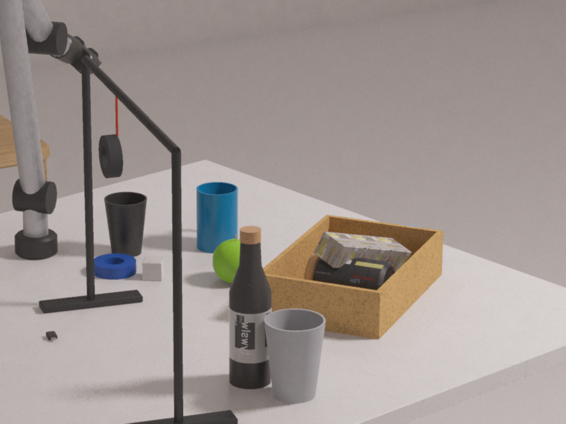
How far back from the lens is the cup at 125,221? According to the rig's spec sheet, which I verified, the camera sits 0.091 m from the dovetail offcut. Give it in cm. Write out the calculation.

Physical span ≈ 10.6 cm
Edge pixels: (120, 253), (126, 192)
Span in pixels = √((126 − 120)² + (253 − 192)²) = 61 px
Focal length ≈ 2220 px
Distance = focal length × physical span ÷ span in pixels = 2220 × 10.6 ÷ 61 = 385.8 cm
